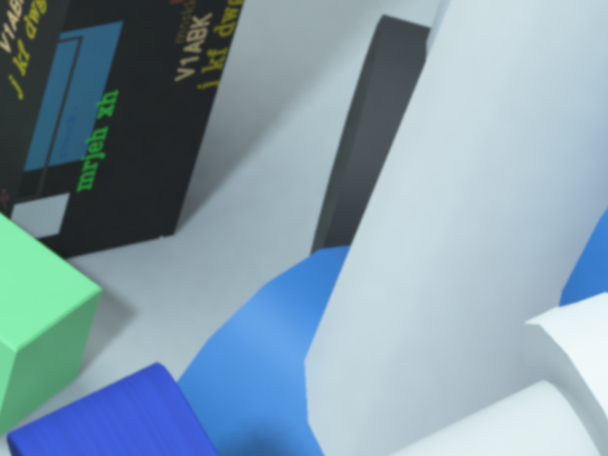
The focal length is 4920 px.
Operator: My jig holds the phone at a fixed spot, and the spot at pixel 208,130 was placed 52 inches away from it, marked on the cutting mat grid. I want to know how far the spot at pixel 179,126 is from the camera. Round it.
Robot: 49 inches.
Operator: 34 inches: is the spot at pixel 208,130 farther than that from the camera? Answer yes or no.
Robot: Yes.
